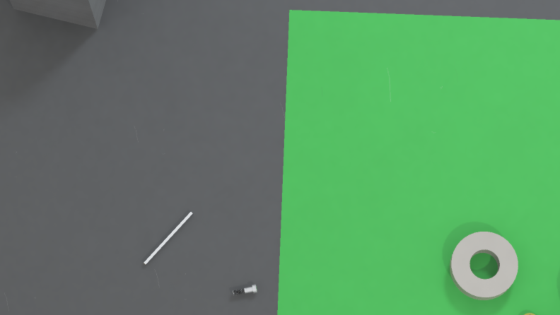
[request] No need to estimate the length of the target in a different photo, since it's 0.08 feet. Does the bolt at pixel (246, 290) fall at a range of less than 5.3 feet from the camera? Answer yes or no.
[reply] No
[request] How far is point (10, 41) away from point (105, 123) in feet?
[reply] Approx. 0.5 feet
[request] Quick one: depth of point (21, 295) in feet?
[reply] Approx. 6.6 feet
